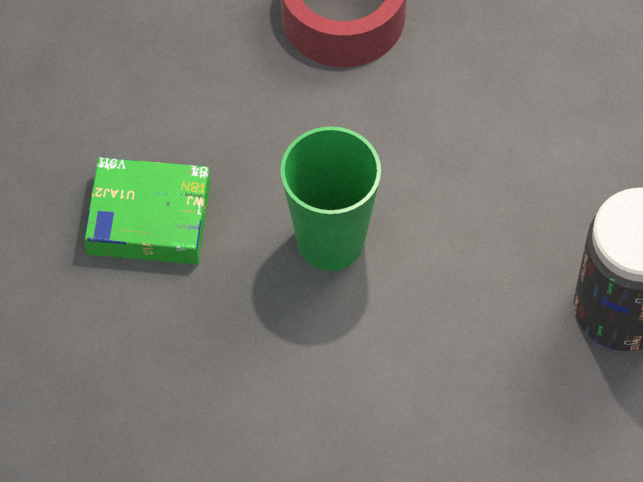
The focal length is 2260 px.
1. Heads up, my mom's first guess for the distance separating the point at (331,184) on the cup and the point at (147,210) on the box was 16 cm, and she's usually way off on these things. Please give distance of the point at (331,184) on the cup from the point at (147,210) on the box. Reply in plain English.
Roughly 14 cm.
